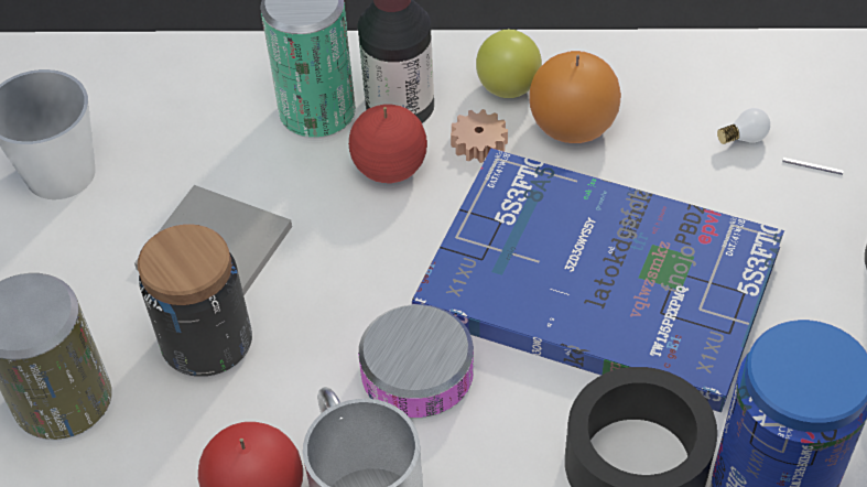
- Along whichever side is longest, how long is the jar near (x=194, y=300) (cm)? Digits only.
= 11.4
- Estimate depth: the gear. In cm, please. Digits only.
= 117.3
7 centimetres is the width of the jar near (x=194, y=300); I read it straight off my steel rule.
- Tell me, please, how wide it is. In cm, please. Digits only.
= 7
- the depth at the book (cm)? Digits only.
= 110.3
